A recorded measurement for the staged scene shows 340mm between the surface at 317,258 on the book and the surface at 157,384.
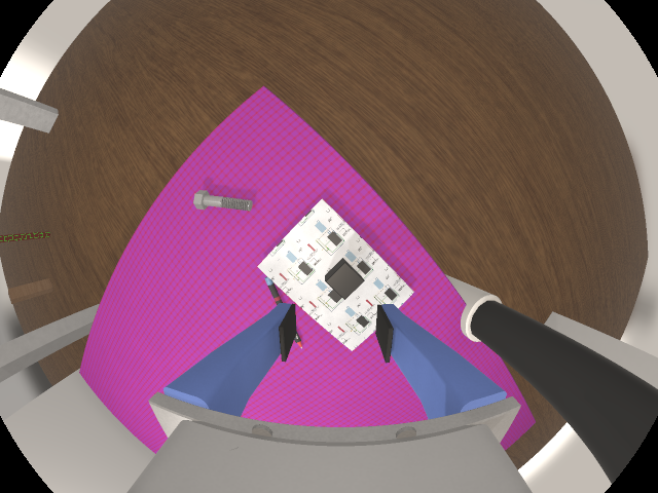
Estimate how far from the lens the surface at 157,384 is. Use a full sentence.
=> The depth at the surface at 157,384 is 251mm.
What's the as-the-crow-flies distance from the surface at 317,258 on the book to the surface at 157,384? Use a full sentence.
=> The direct distance between the surface at 317,258 on the book and the surface at 157,384 works out to 340mm.
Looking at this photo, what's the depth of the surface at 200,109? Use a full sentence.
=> The camera is separated from the surface at 200,109 by 674mm.
